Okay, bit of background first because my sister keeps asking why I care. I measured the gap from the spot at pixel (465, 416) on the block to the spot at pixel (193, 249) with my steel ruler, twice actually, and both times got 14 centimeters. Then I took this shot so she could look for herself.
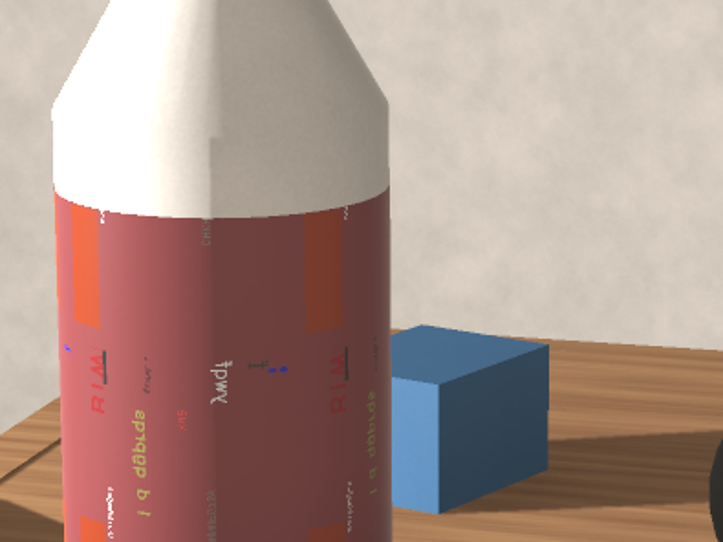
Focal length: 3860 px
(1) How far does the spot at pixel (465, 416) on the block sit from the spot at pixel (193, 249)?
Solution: 14 centimeters
